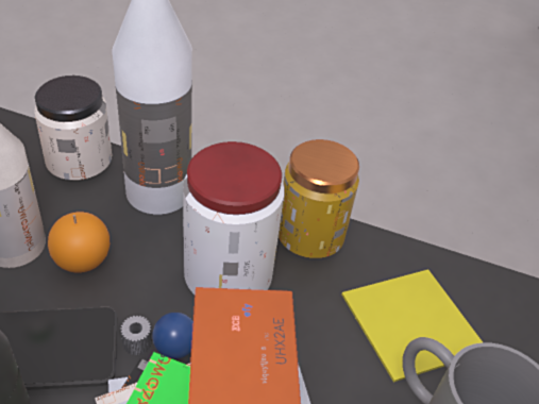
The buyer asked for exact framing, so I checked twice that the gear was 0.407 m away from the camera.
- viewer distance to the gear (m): 0.407
